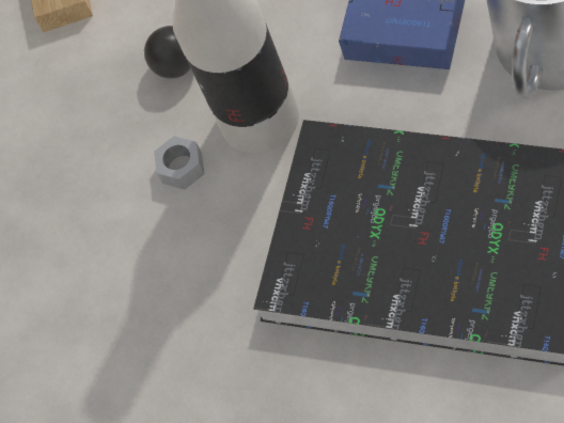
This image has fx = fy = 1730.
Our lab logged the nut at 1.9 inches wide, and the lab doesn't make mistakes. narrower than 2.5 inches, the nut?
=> yep
